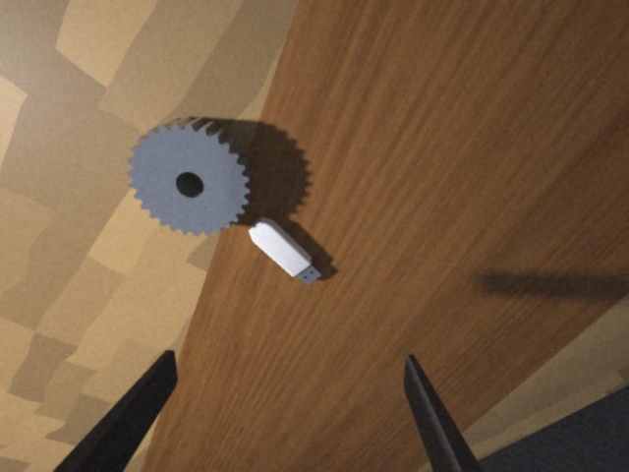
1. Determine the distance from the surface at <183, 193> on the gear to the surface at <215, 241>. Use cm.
About 4.2 cm.
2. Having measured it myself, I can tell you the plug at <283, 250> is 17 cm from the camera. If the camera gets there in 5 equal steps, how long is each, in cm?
3.4 cm.
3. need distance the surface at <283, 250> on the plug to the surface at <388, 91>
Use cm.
About 9.6 cm.
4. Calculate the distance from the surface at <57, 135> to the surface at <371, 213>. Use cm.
About 16.1 cm.
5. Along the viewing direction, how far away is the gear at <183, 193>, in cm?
About 14.3 cm.
